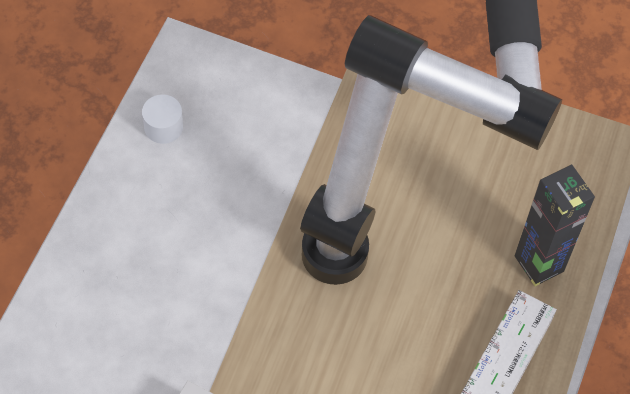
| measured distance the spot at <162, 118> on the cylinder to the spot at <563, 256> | 0.5 m |
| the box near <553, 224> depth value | 1.61 m |
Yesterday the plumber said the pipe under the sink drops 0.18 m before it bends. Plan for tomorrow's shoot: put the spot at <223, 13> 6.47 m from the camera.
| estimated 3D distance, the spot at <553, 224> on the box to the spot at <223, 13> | 1.49 m |
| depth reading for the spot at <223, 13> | 2.98 m |
